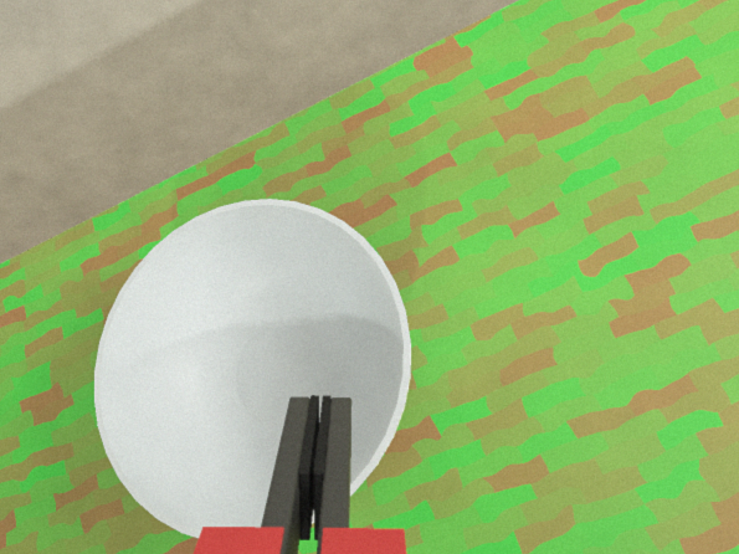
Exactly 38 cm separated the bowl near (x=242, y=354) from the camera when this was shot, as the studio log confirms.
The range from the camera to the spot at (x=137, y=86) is 90.2 cm.
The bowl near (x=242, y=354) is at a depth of 38 cm.
